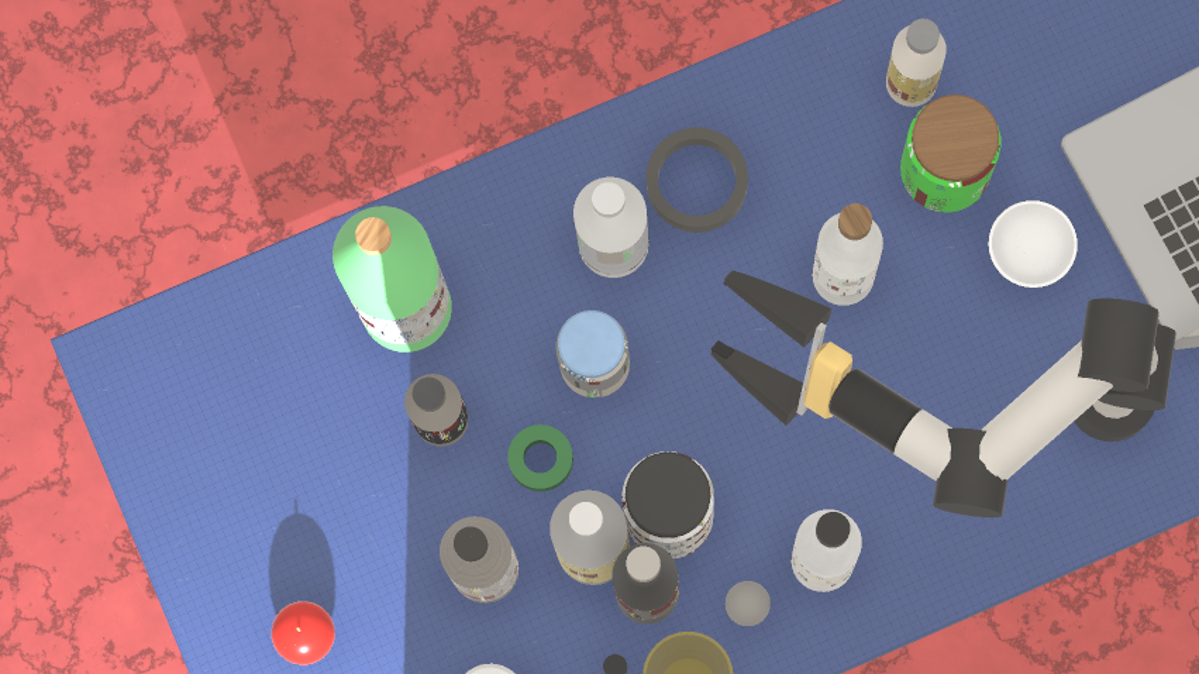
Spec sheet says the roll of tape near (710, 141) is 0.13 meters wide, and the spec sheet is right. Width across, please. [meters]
0.13 meters wide.
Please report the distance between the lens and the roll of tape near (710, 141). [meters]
4.02 meters.
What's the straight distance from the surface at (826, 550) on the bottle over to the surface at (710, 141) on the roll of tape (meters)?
It comes to 0.63 meters.
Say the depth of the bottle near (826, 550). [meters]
3.72 meters.
